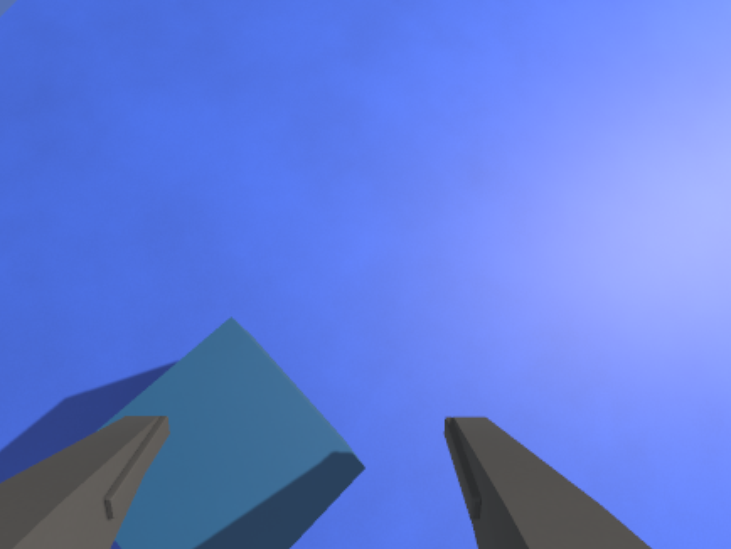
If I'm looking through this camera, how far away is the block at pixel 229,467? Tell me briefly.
About 110 millimeters.

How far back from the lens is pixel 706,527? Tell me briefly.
177 millimeters.

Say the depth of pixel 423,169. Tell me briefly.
197 millimeters.

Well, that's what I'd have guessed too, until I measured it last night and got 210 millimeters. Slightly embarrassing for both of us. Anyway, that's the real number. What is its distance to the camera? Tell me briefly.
210 millimeters from the camera.

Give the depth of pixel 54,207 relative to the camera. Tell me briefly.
That's 182 millimeters.

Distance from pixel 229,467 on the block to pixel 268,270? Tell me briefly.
Straight line: 89 millimeters.

